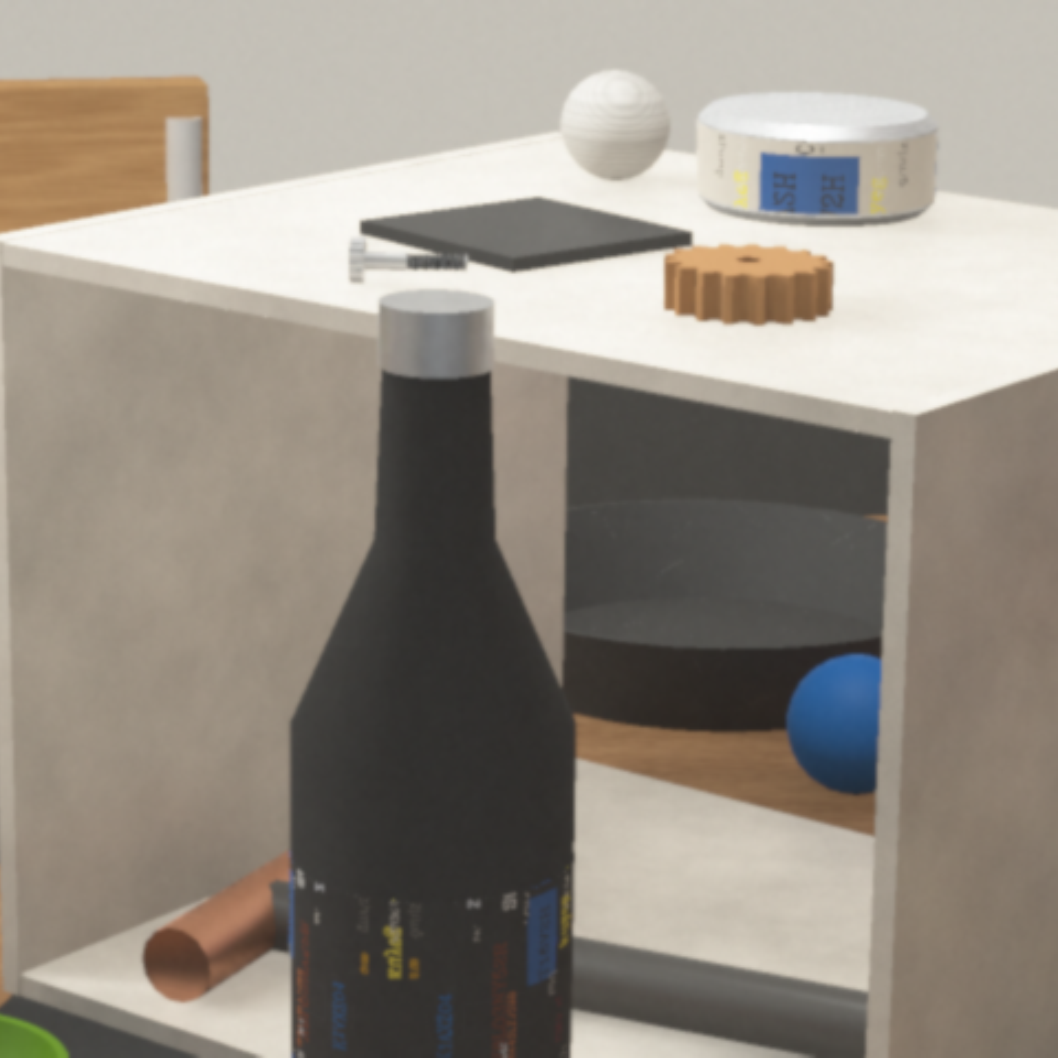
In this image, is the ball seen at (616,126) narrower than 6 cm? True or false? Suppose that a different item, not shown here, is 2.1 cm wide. True.
